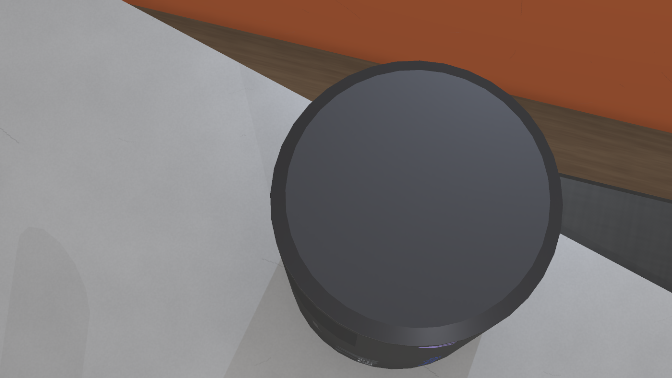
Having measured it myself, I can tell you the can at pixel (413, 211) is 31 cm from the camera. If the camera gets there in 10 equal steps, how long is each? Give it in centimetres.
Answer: 3.1 cm
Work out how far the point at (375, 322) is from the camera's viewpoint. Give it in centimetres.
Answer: Around 30.3 cm
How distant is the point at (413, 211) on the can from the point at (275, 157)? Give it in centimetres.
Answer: Around 15.1 cm
